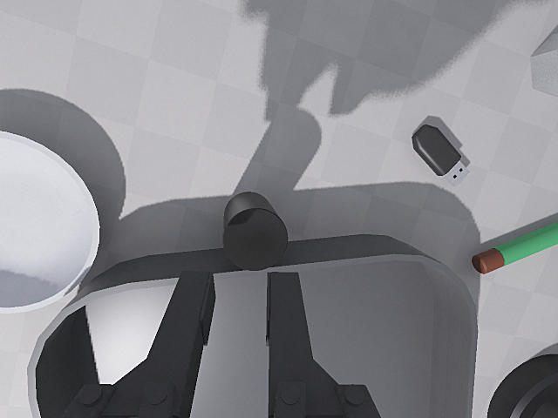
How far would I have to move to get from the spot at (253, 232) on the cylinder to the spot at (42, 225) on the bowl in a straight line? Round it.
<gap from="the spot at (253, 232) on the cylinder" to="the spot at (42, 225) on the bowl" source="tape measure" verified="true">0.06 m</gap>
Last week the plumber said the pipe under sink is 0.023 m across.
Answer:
0.06 m
